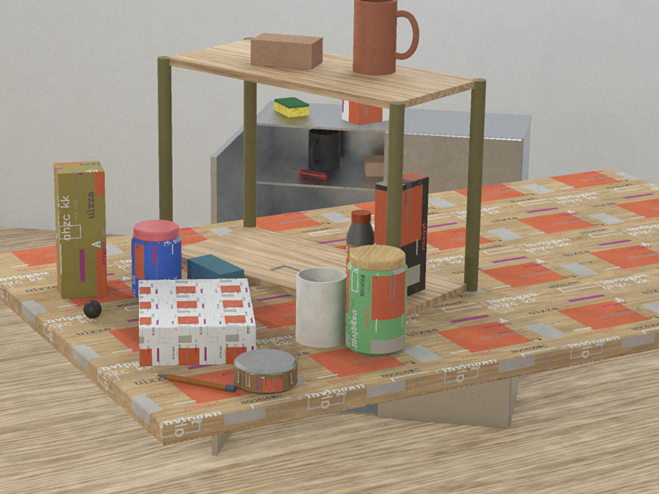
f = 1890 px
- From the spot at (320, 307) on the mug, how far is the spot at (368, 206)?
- ~2.3 ft
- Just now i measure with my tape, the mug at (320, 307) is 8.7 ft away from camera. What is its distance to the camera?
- The answer is 8.7 ft.
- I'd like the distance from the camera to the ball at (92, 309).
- The depth is 9 ft.
